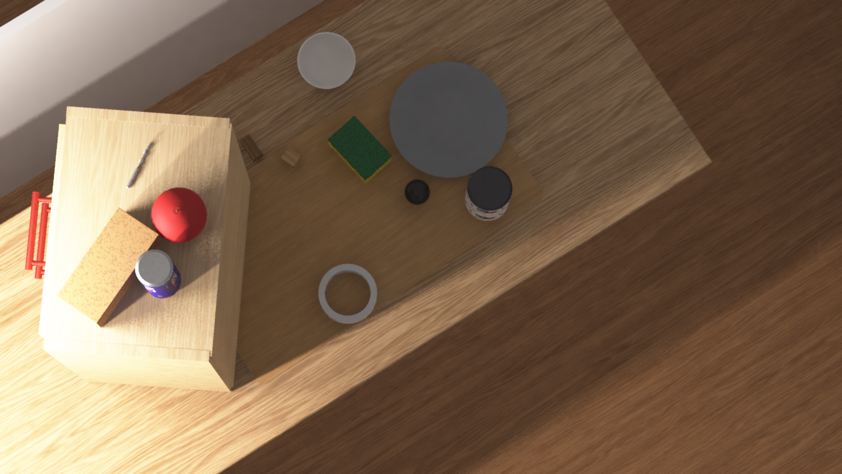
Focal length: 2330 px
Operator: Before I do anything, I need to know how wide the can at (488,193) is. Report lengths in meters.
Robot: Just about 0.07 meters.
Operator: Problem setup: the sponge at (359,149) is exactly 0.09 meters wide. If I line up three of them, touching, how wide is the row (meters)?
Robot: Going by the figure you gave, it's 0.27 meters.
